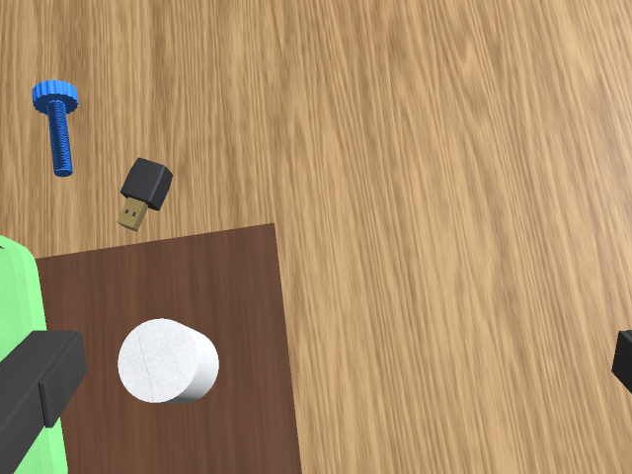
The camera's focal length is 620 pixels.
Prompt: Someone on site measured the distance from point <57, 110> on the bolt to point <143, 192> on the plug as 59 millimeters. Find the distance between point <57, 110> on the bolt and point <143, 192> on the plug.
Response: 59 millimeters.

